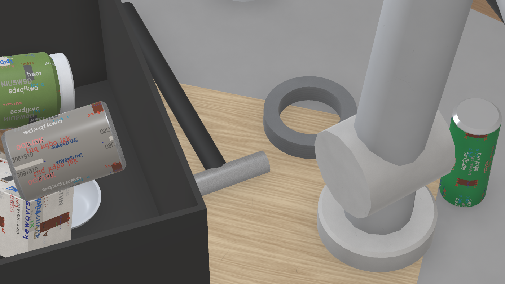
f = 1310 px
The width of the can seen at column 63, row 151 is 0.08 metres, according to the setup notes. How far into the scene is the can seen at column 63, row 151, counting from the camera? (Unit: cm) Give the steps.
True size = 8.0 cm (from the question)
Endpoints: (52, 116), (74, 186)
Size in the image = √((74 - 52)² + (186 - 116)²) = 73 px
Depth = focal length · true size / size in the image = 1310 · 8.0 / 73 = 143.6 cm
